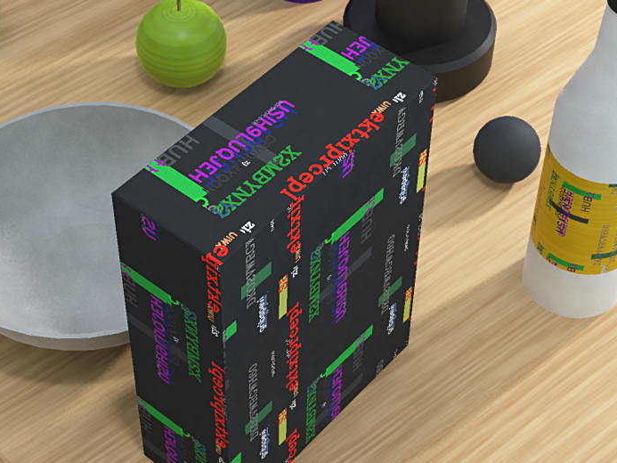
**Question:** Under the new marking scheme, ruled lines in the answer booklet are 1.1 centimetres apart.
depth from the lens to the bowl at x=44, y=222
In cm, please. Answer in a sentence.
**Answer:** It's 89.9 centimetres away.

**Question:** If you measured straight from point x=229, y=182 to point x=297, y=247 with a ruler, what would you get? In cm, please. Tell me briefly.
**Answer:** Estimated: 4.6 centimetres.

